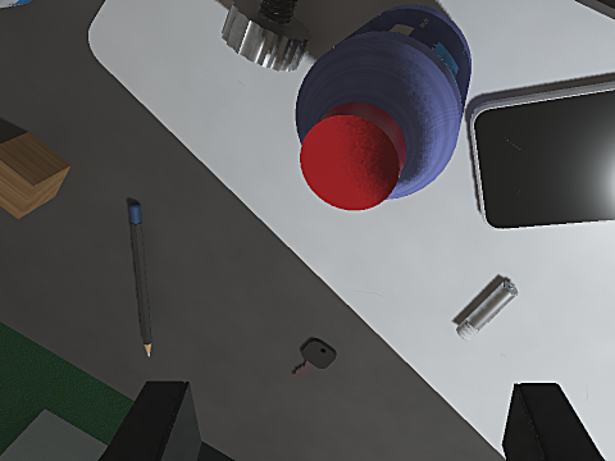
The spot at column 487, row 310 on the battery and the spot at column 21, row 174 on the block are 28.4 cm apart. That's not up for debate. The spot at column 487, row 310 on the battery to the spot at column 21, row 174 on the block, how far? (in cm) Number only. 28.4
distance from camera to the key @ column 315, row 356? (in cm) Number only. 36.5
